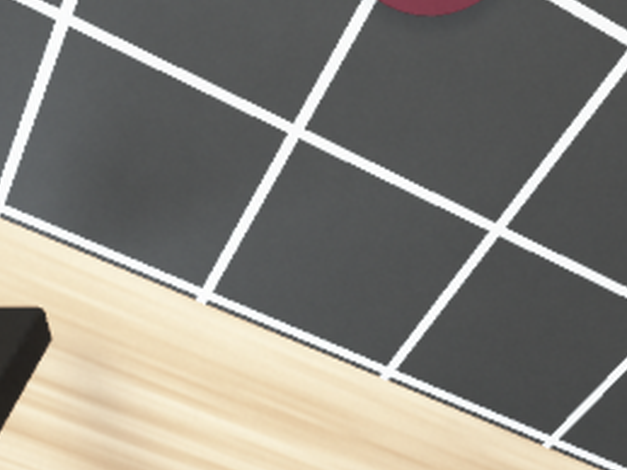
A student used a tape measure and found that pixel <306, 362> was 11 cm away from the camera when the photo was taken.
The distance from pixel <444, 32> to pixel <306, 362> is 5 cm.
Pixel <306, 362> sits 11 cm from the camera.
